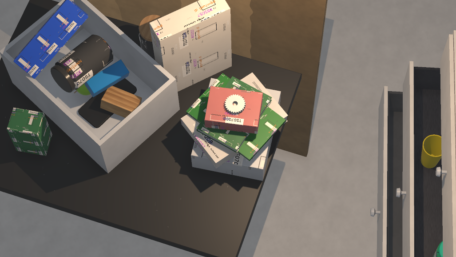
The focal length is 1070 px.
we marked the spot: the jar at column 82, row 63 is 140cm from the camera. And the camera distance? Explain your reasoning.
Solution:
Depth = 140.0 cm, as given
So the depth is 140.0 cm.
